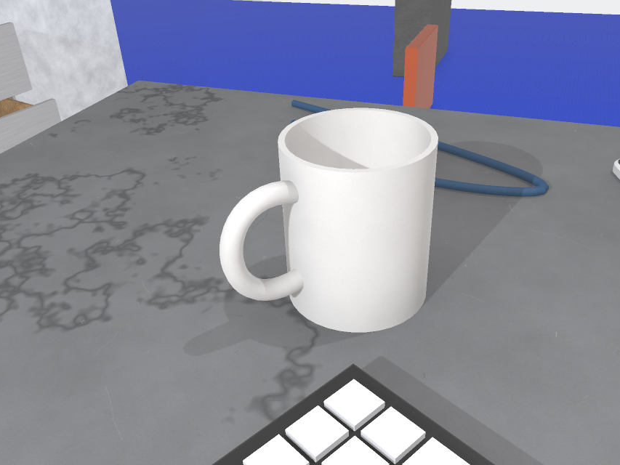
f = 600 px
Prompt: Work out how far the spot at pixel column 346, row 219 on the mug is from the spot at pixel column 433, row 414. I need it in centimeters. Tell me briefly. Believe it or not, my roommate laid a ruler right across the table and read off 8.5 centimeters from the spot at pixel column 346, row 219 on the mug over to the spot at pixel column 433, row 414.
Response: I get 8.5 centimeters.

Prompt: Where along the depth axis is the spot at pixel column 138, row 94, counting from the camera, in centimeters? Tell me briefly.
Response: Depth: 58 centimeters.

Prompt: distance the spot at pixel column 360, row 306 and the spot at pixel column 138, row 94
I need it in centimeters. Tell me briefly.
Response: 39.7 centimeters

